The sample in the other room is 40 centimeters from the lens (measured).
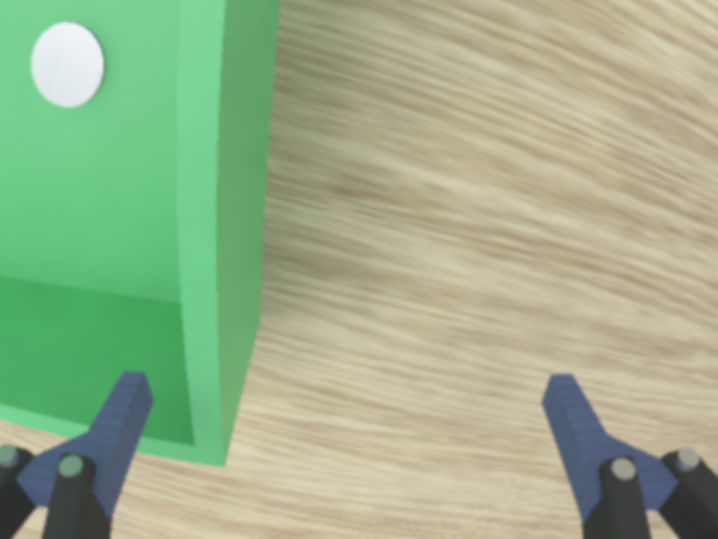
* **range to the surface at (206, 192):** 8.3 centimeters
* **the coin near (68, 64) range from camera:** 12.3 centimeters
